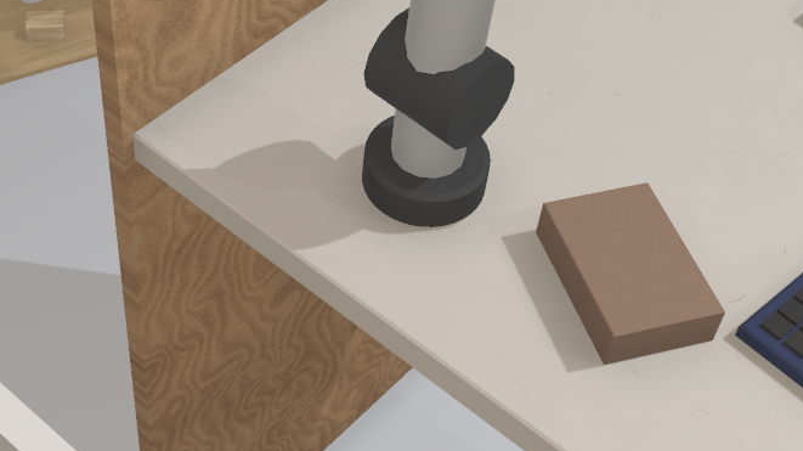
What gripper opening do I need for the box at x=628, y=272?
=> 0.088 m, roughly.
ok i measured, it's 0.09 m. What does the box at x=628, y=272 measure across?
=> The stated value is 0.09 m.
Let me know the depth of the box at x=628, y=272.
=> It's 0.946 m away.
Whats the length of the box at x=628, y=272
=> 0.127 m.
